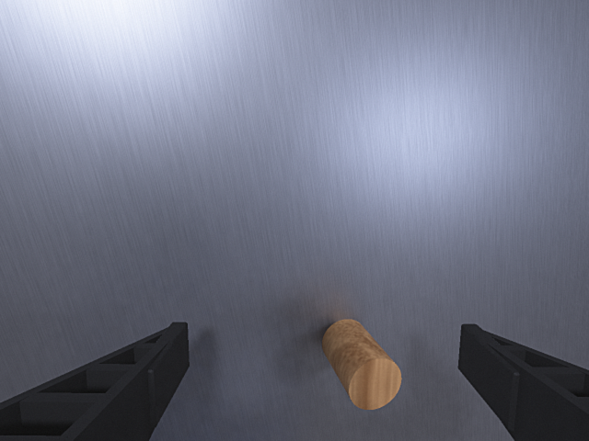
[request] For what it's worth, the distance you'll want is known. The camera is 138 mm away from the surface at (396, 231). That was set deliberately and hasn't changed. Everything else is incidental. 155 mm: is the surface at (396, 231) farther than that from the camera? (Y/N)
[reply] N
